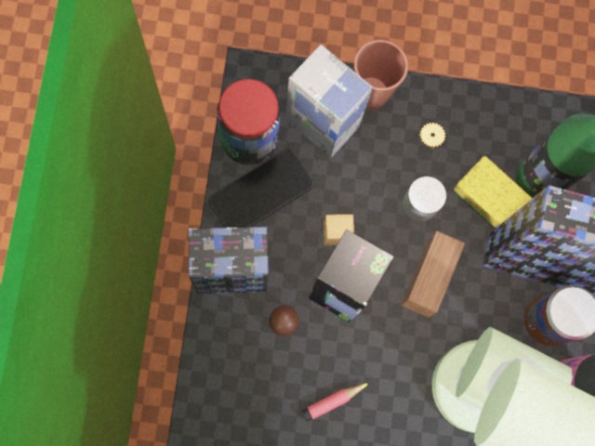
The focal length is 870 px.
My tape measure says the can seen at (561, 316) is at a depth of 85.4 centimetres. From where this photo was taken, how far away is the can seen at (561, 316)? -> 85.4 centimetres
